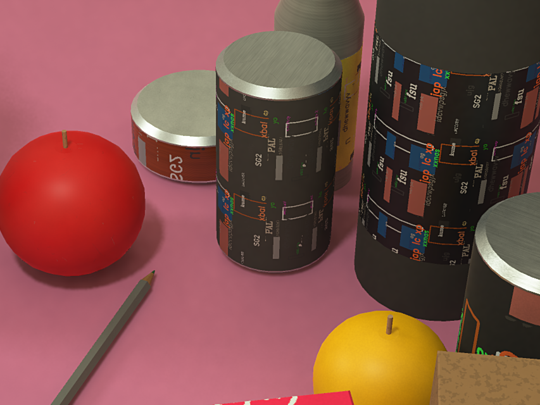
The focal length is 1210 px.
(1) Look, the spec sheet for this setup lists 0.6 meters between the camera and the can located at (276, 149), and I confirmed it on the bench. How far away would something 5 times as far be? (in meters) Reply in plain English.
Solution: It works out to 3 meters.
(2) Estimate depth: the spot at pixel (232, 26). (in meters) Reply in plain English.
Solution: 0.87 meters.
